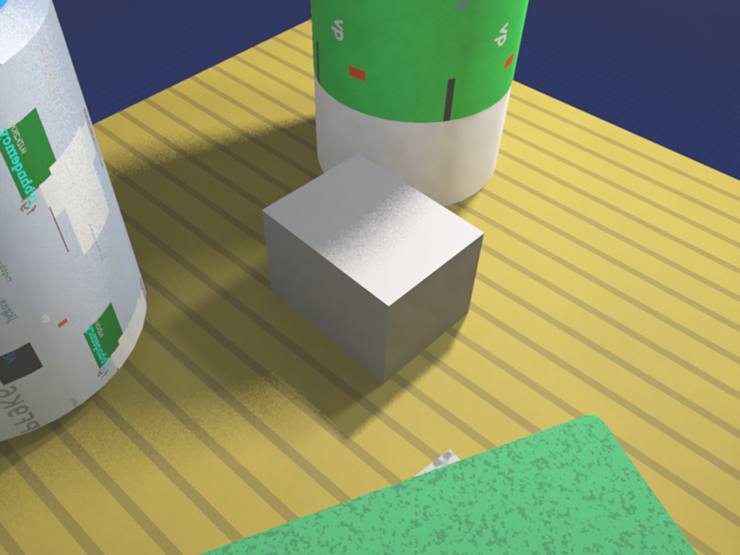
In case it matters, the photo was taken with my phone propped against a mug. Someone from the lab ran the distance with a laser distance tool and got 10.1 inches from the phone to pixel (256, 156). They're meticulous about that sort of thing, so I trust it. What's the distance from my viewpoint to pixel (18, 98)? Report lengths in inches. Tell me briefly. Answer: Relative to the camera, pixel (18, 98) sits at a depth of 4.9 inches.
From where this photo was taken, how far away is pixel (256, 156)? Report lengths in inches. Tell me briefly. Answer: The distance from the camera to pixel (256, 156) is 10.1 inches.
